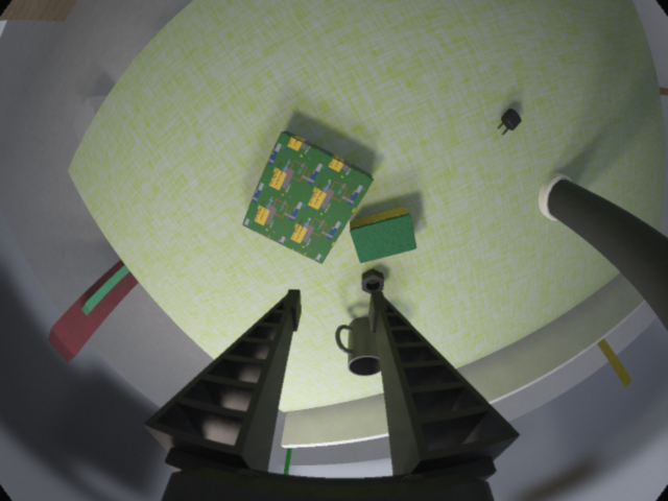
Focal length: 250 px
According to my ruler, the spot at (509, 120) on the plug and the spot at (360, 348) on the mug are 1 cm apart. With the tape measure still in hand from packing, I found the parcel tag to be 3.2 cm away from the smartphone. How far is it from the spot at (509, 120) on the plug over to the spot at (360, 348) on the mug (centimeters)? It looks closer to 45.1 cm, so I'd double-check that 1 cm.
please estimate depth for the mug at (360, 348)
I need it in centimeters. Roughly 43 cm from the viewpoint.
